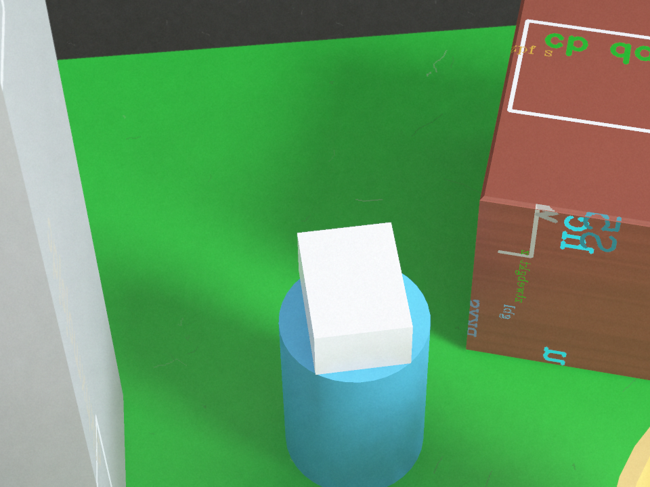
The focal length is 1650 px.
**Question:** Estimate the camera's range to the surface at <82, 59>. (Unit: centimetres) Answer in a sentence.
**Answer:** It's roughly 44.7 cm from the lens.

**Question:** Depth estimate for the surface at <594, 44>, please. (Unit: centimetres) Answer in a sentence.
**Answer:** The camera is 37 cm from the surface at <594, 44>.

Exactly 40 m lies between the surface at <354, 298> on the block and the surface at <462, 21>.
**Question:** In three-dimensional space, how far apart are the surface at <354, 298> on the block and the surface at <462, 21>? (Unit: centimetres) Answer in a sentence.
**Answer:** About 39.6 cm, going by the photo. Is 40 m a typo?

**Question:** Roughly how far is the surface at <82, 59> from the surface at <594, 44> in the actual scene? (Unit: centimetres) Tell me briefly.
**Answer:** About 14.8 cm apart.

